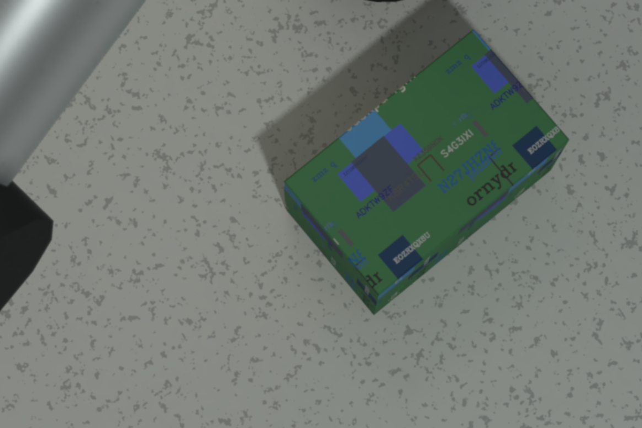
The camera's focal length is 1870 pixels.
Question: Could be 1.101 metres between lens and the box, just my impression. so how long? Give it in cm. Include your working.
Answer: Distance from the camera ≈ 90.7 cm
Endpoints: (322, 253), (524, 87)
Span in pixels = sqrt((524 - 322)^2 + (253 - 87)^2) = 261 px
Actual span = distance from the camera * span in pixels / focal length = 90.7 * 261 / 1870 = 12.7 cm
